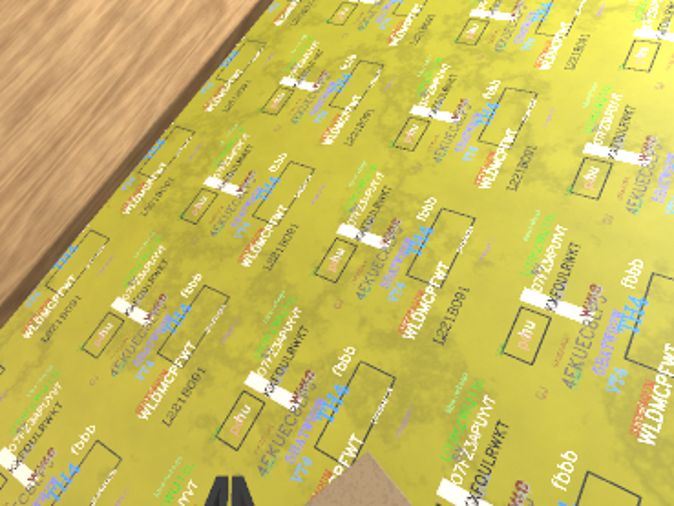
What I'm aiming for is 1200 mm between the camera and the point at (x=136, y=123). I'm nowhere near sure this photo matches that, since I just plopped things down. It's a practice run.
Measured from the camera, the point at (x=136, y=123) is 732 mm away.
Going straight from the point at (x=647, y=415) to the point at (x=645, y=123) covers 280 mm.
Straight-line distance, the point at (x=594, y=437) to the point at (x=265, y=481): 238 mm.
